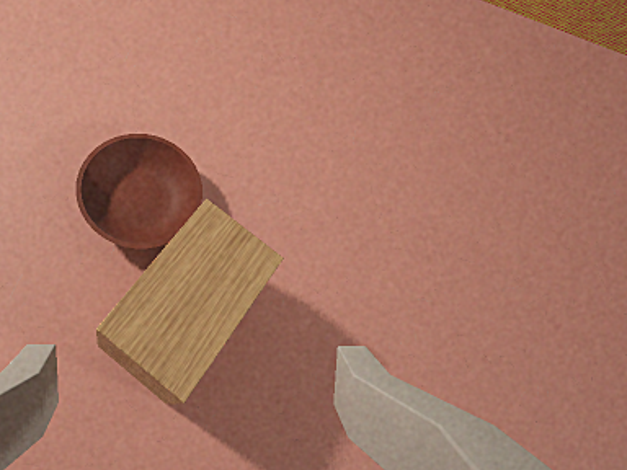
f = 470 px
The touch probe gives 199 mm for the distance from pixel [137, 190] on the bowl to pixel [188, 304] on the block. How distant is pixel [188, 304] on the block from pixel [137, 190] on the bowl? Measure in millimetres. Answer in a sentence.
The Euclidean distance from pixel [137, 190] on the bowl to pixel [188, 304] on the block measures 199 mm.

